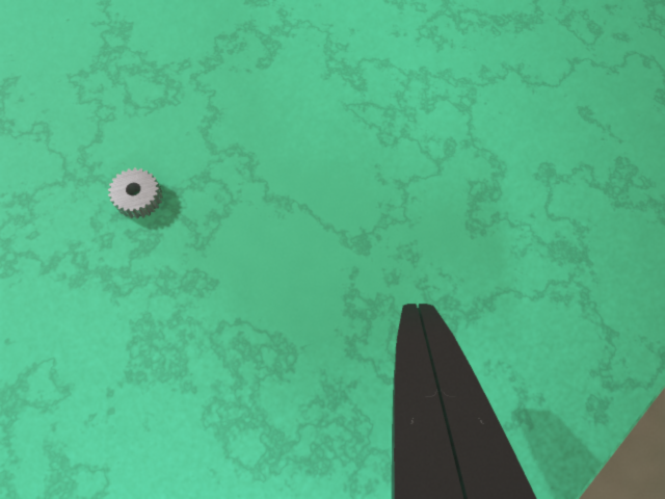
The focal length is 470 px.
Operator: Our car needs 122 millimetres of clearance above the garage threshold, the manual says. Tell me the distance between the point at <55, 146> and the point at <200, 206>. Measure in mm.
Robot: Around 79 mm
